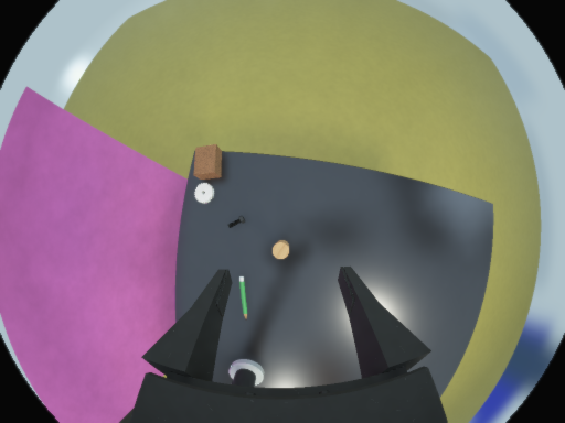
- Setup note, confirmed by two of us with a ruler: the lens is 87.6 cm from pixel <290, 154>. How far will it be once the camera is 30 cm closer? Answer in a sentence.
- That comes to 57.6 cm.
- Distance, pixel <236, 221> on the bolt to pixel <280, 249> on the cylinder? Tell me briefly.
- Straight line: 9.9 cm.
